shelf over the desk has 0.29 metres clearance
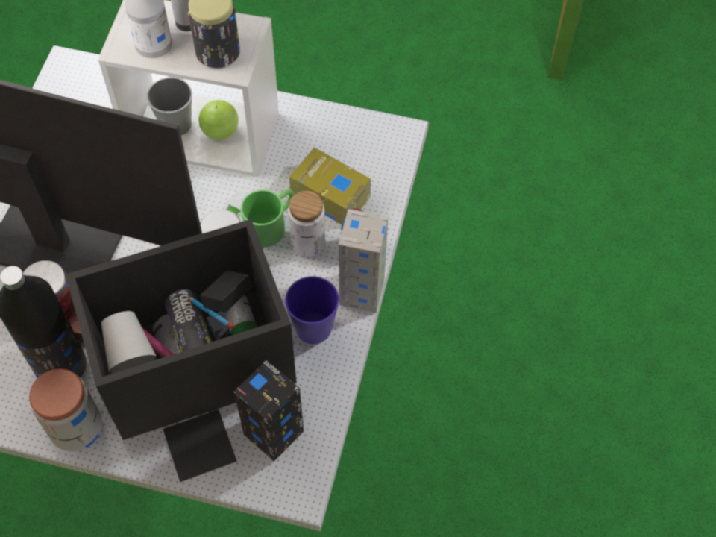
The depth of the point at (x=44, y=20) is 3.36 metres.
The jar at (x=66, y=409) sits 1.65 metres from the camera.
